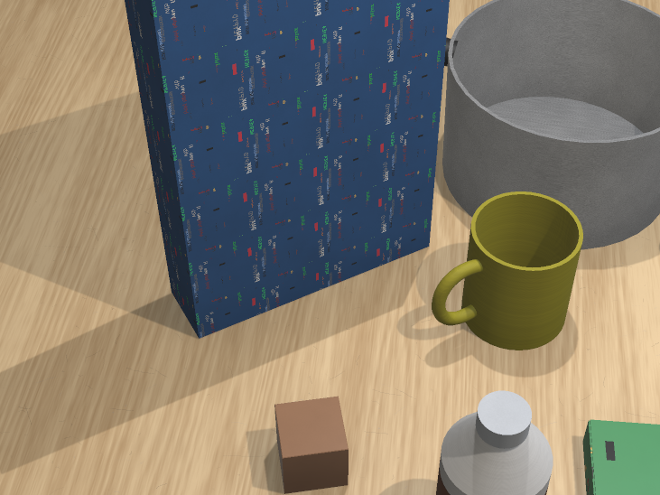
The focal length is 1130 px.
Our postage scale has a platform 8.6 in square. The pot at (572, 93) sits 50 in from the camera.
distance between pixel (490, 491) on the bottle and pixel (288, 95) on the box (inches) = 14
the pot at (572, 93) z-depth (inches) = 50
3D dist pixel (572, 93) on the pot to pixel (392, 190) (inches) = 13
